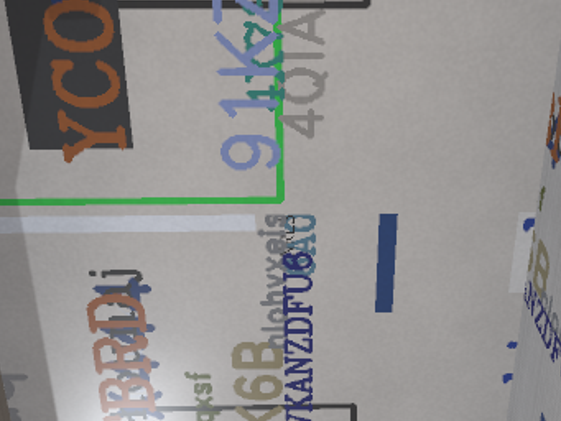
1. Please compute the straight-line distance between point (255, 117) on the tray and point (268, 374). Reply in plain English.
A straight line from point (255, 117) on the tray to point (268, 374) would be 5.3 cm long.
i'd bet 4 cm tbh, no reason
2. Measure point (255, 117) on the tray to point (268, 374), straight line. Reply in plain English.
The straight-line distance between point (255, 117) on the tray and point (268, 374) is 5.3 cm.
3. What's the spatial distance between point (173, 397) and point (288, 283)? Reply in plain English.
The segment joining point (173, 397) and point (288, 283) has a length of 3.4 cm.
